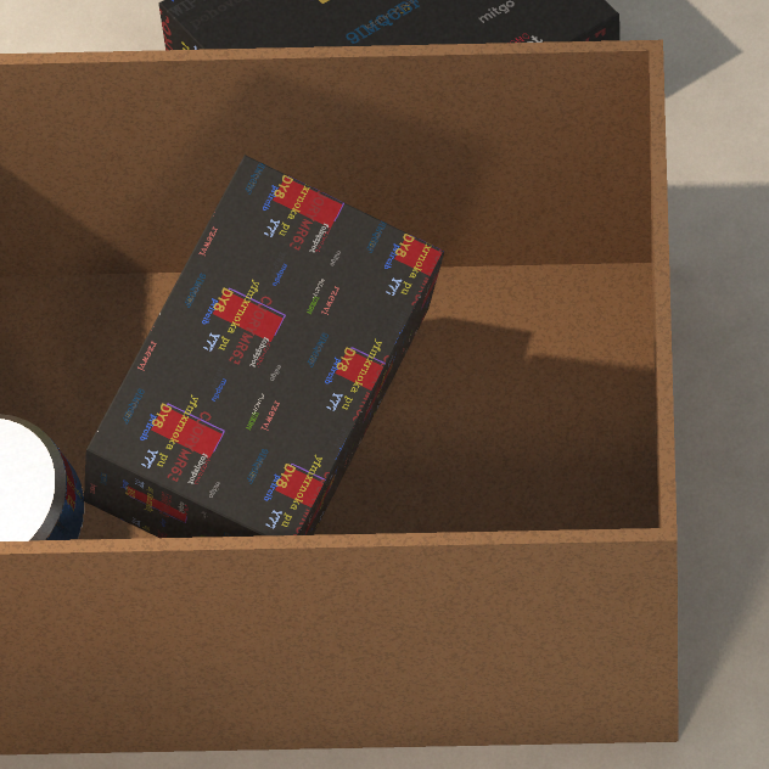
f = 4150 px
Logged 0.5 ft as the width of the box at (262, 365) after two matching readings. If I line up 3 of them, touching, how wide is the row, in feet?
1.5 ft.
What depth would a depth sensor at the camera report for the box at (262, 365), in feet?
Roughly 8.6 ft.
